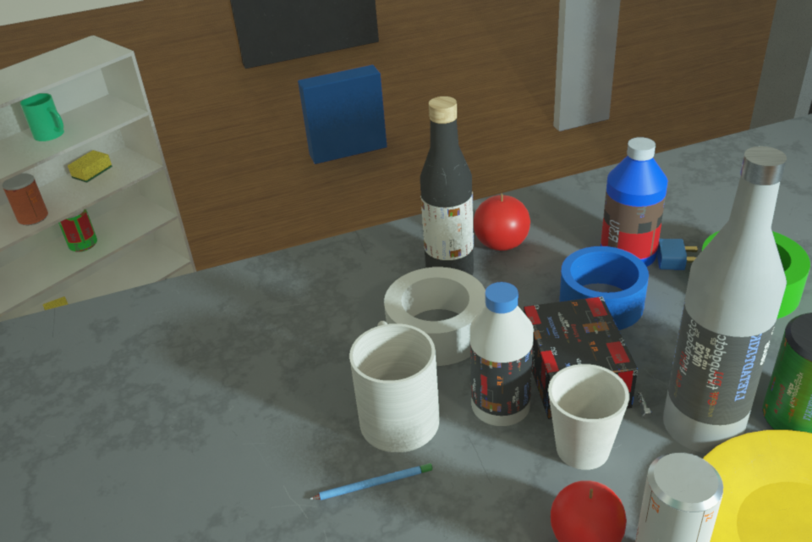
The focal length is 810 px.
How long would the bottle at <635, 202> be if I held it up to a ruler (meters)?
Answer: 0.136
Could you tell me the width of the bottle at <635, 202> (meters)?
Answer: 0.066
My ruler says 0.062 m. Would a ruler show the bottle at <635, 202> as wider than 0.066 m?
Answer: No.
